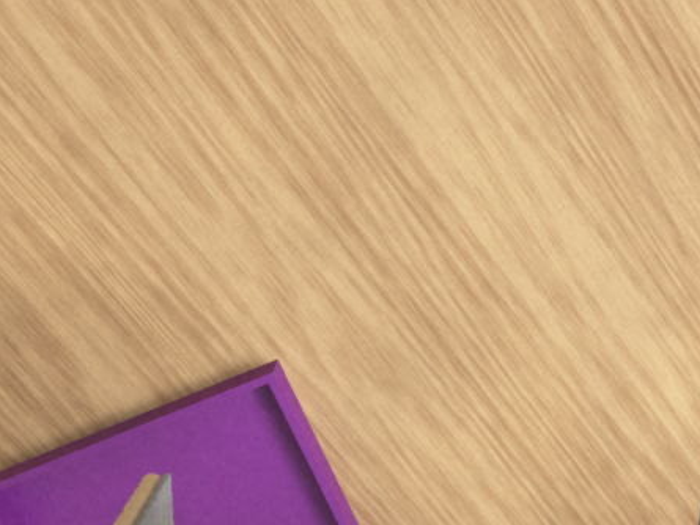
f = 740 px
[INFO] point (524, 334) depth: 28.2 centimetres
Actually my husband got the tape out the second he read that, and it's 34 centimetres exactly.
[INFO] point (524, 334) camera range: 34 centimetres
